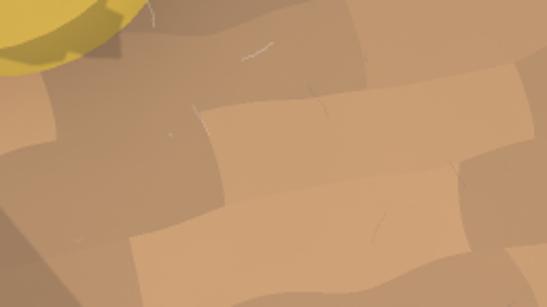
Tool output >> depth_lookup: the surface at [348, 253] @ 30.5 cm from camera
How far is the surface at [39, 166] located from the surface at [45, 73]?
about 3 cm
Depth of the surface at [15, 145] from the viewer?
about 32.5 cm
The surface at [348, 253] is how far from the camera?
30.5 cm
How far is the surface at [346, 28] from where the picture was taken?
about 31.9 cm
